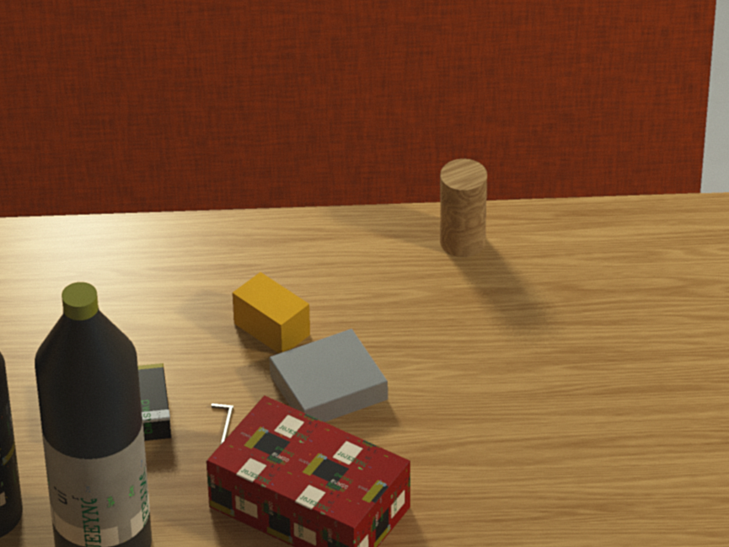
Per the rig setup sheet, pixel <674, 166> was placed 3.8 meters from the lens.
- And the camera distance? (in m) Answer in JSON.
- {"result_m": 3.8}
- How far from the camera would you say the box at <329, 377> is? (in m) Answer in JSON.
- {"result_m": 3.14}
